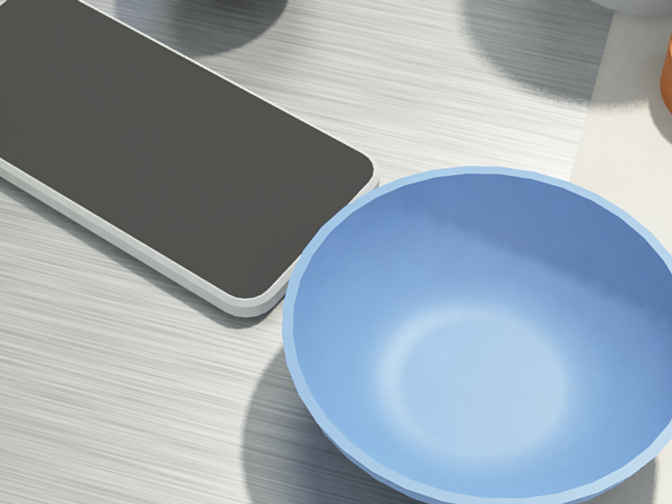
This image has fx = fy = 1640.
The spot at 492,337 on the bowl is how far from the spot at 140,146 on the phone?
approx. 128 mm
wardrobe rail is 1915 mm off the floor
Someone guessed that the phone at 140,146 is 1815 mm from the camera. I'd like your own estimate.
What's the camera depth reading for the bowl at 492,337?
approx. 480 mm
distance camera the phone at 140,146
approx. 519 mm
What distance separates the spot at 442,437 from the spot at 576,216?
approx. 77 mm
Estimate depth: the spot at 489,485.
approx. 446 mm
